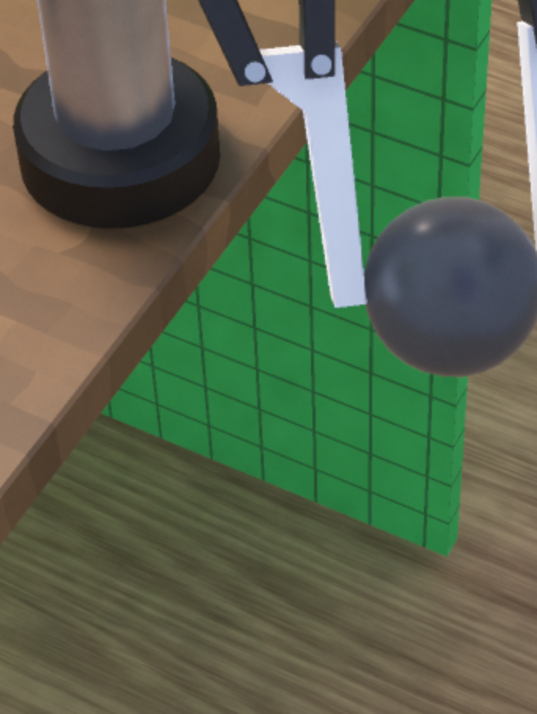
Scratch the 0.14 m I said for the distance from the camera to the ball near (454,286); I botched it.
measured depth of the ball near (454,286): 0.444 m
